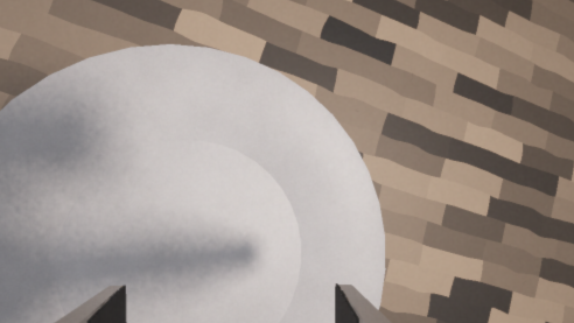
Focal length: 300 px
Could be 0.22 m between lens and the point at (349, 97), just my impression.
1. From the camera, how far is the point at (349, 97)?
0.194 m
